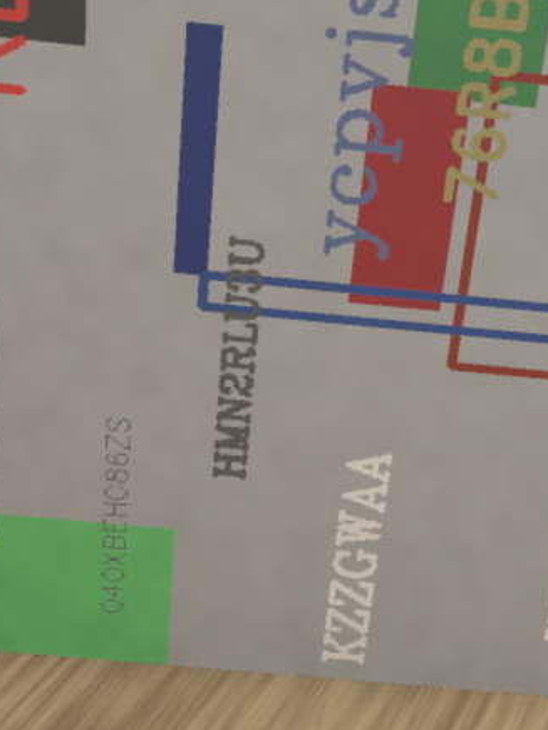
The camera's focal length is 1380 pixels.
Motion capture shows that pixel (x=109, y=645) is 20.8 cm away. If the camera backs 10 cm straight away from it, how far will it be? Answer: It works out to 30.8 cm.
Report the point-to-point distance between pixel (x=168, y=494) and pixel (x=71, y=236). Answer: Between pixel (x=168, y=494) and pixel (x=71, y=236), the distance is 4 cm.
